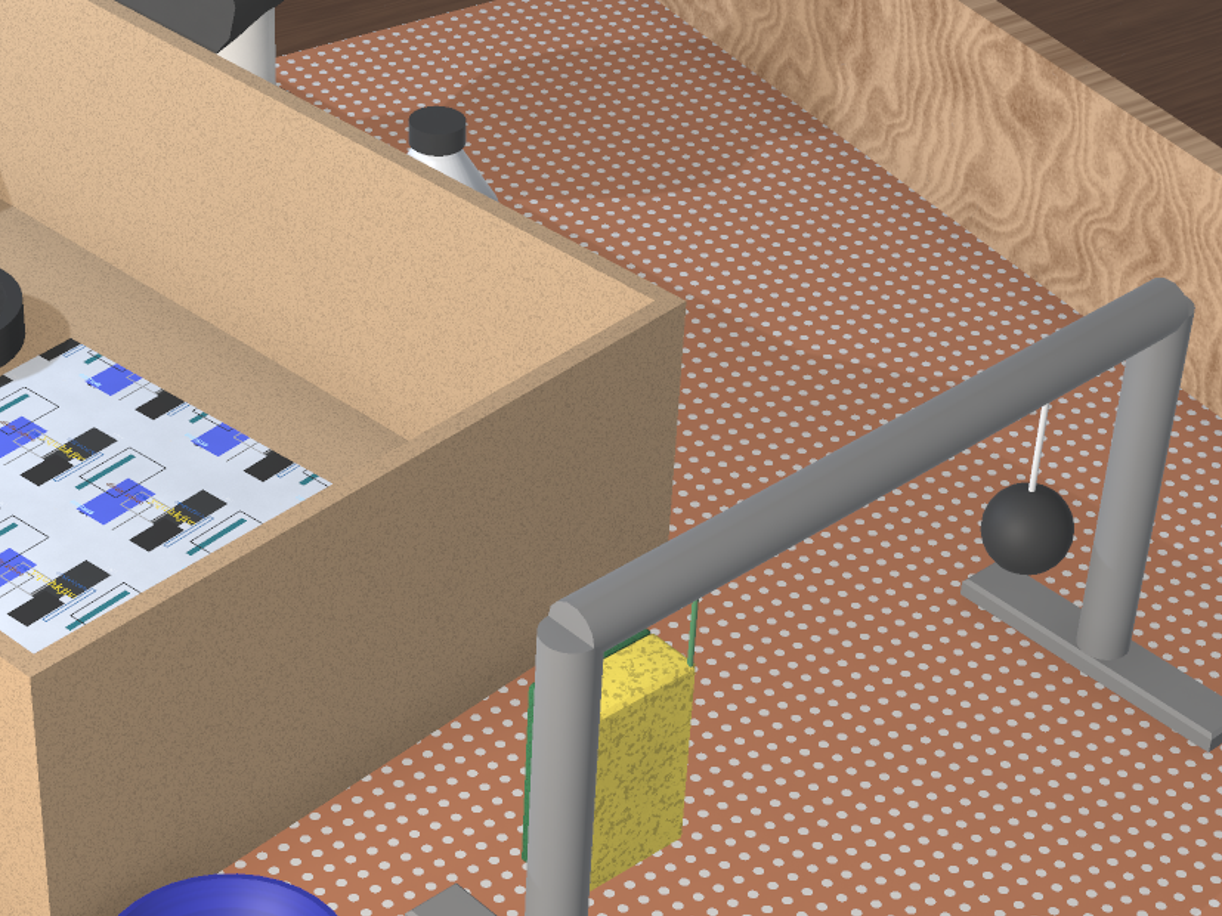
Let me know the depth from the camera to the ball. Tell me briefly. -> Roughly 1.4 metres from the viewpoint.
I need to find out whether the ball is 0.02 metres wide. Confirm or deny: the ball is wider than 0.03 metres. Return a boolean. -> true
